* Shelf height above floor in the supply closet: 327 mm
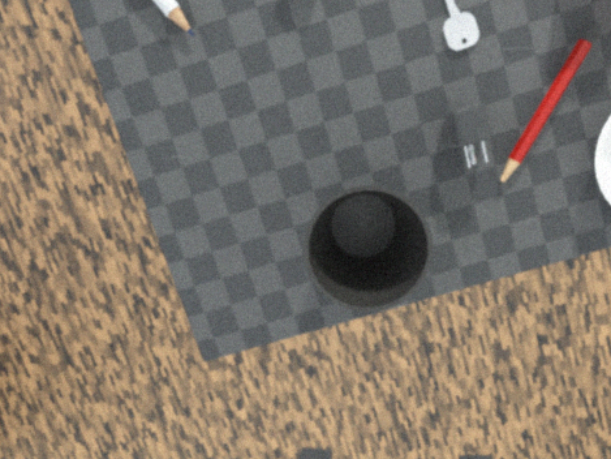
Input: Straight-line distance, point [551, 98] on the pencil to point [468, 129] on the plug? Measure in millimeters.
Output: 72
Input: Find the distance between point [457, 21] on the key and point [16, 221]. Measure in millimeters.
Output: 1281
